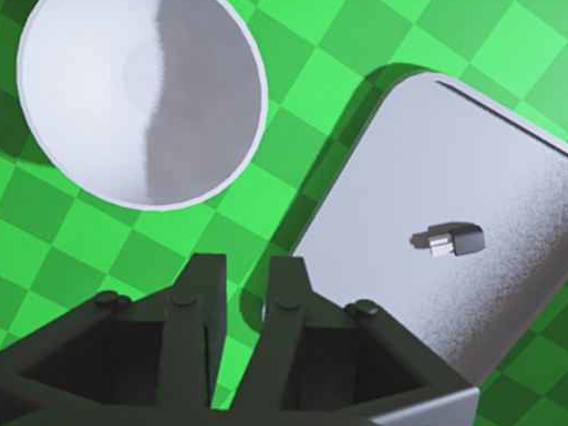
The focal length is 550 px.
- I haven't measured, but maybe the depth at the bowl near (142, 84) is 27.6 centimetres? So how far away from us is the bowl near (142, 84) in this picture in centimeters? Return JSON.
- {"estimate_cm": 35}
